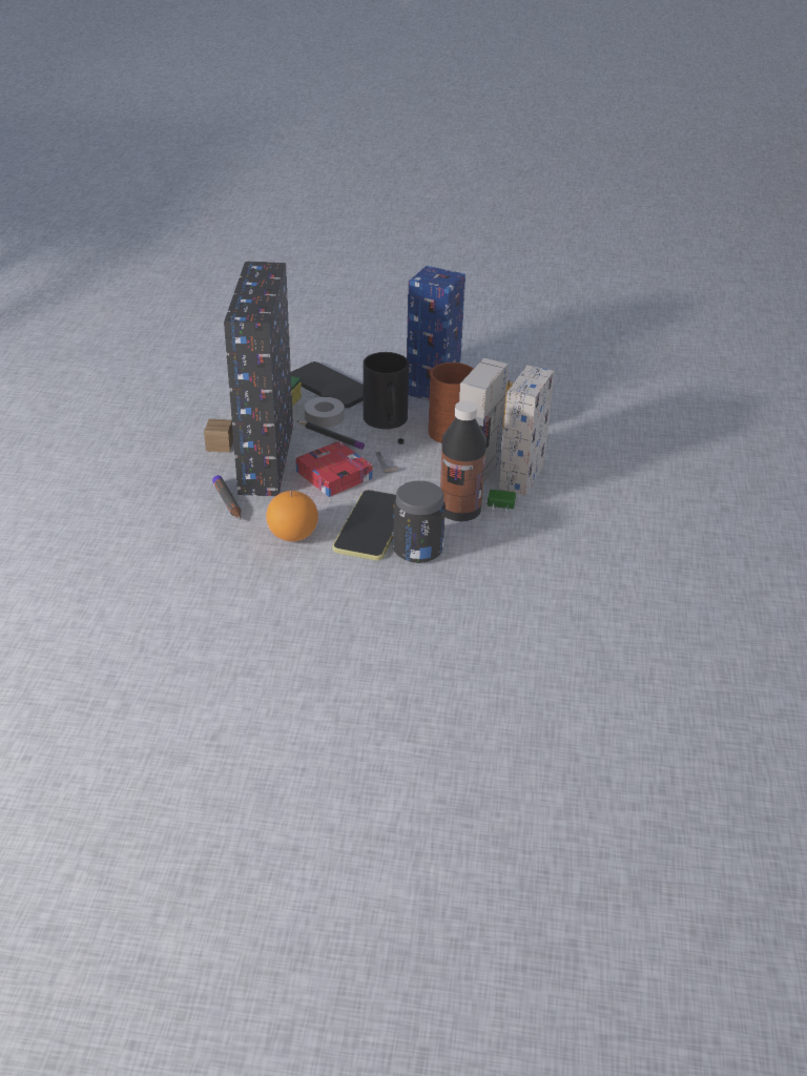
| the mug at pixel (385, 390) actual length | 0.12 meters |
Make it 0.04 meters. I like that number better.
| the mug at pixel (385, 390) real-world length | 0.12 meters |
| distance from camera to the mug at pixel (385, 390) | 1.8 meters |
